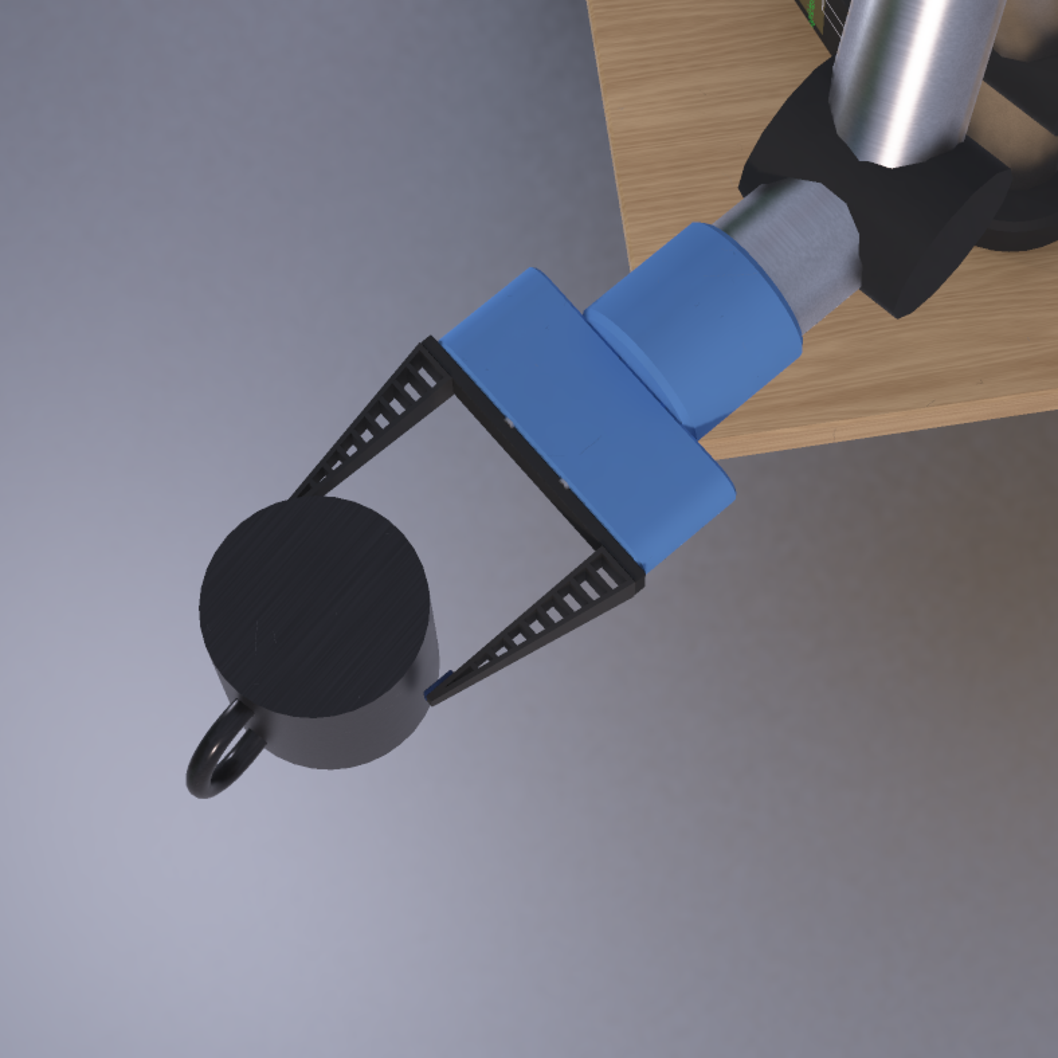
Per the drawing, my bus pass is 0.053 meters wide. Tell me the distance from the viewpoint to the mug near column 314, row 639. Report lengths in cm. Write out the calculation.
Real size ≈ 9.6 cm
Endpoints: (204, 642), (440, 661)
Size in pixels = √((440 − 204)² + (661 − 642)²) = 237 px
Focal length ≈ 3510 px
Distance = focal length × real size / size in pixels = 3510 × 9.6 / 237 = 142.2 cm
